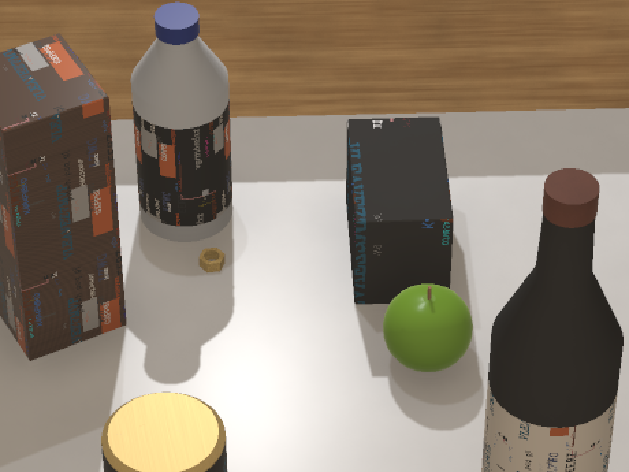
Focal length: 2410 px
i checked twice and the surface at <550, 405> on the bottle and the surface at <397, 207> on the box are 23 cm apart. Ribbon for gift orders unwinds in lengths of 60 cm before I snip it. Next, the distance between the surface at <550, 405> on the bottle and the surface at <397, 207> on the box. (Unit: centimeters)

23 cm

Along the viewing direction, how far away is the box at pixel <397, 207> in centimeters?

127 cm

